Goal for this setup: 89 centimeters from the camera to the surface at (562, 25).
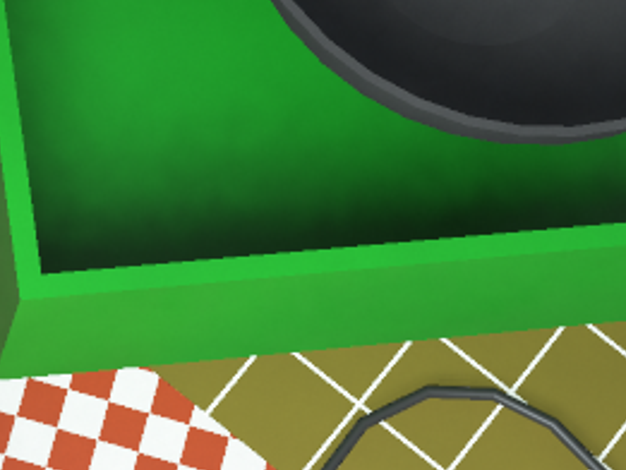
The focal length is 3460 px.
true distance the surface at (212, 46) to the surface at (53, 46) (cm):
4.9
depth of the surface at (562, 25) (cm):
107.5
